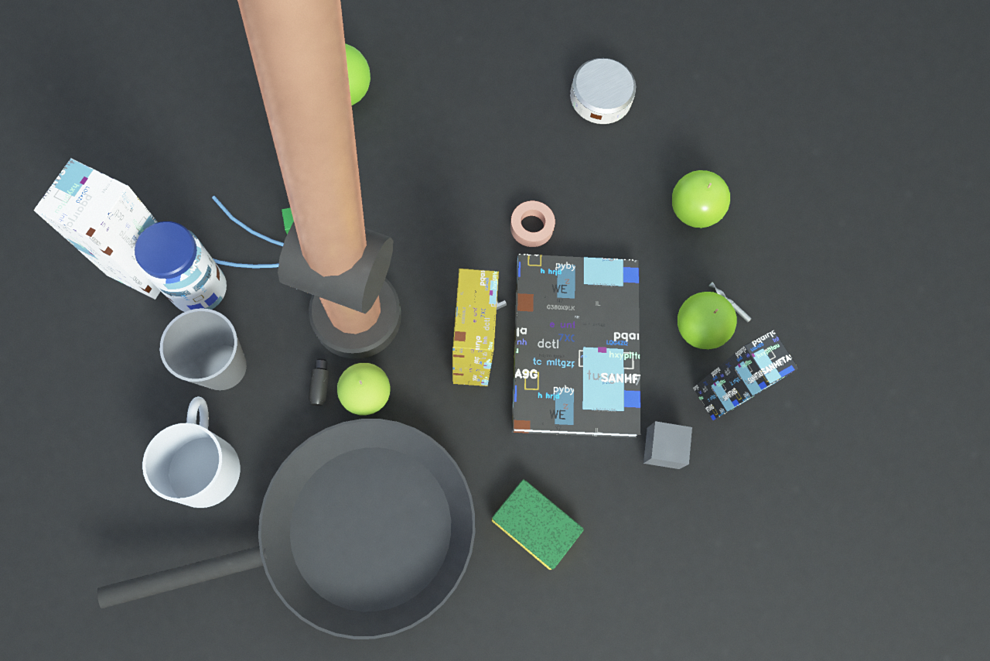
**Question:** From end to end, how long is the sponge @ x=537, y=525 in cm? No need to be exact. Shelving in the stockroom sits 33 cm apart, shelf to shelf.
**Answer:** Approx. 9 cm.

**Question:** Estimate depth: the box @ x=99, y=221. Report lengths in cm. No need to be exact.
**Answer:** Approx. 88 cm.

